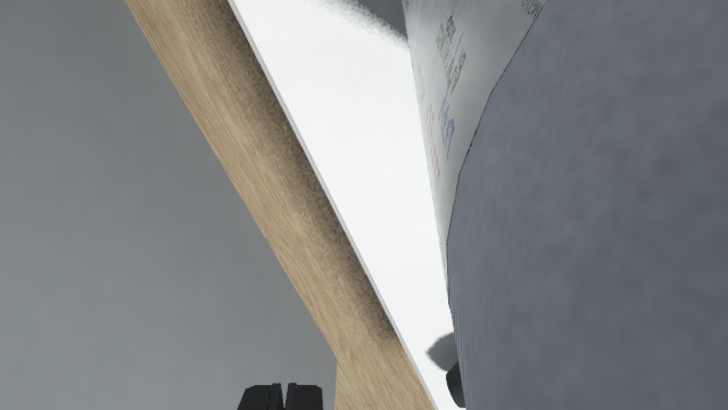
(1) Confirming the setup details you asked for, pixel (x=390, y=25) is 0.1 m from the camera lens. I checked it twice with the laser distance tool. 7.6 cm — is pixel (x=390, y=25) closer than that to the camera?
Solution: No.
